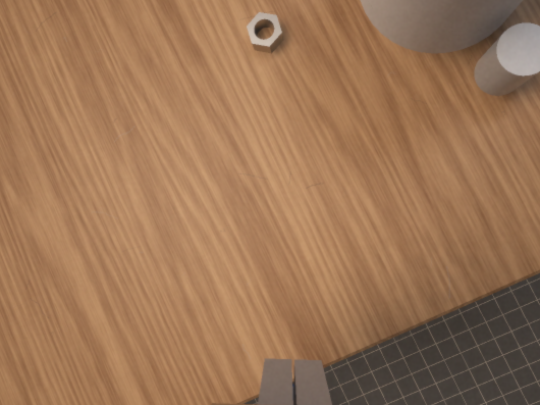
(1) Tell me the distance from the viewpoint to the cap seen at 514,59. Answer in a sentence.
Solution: Seen from the camera, the cap seen at 514,59 lies at a depth of 17 cm.
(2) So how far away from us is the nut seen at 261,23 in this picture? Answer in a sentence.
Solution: The depth at the nut seen at 261,23 is 21 cm.
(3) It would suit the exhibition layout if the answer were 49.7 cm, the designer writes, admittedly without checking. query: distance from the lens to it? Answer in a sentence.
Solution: The range from the camera to the nut seen at 261,23 is 21 cm.
